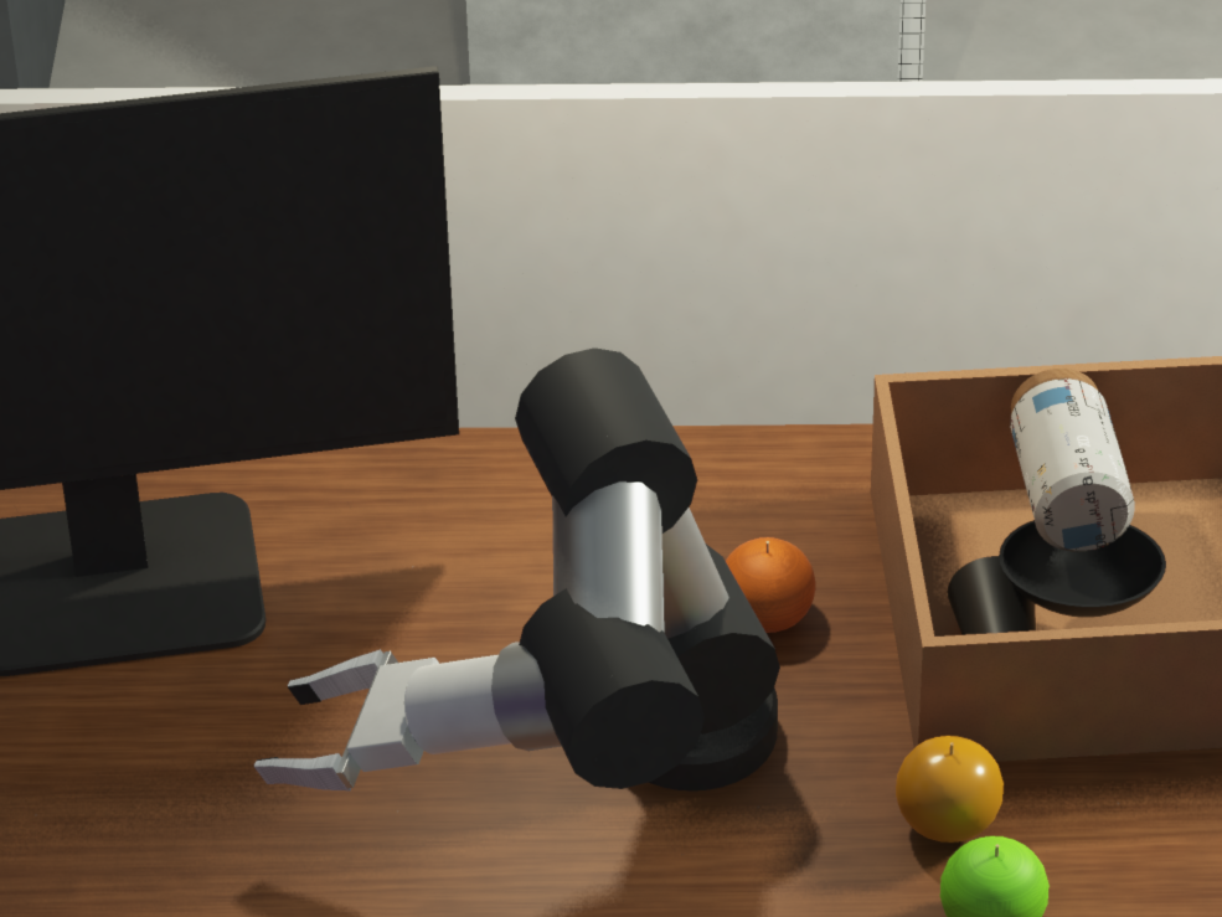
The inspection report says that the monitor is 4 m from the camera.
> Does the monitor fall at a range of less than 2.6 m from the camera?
Nope
